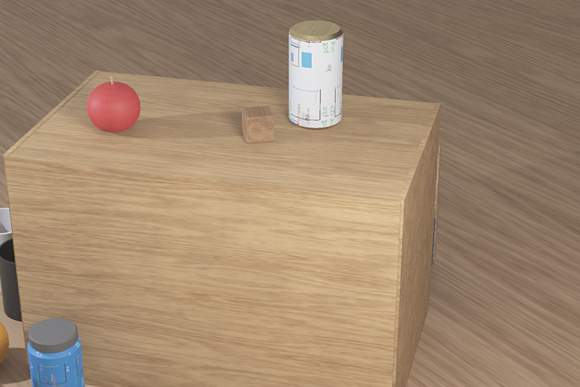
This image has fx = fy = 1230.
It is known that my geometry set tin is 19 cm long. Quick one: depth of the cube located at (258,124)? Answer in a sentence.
Seen from the camera, the cube located at (258,124) lies at a depth of 148 cm.
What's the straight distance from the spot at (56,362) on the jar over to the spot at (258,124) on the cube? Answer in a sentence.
Going straight from the spot at (56,362) on the jar to the spot at (258,124) on the cube covers 37 cm.
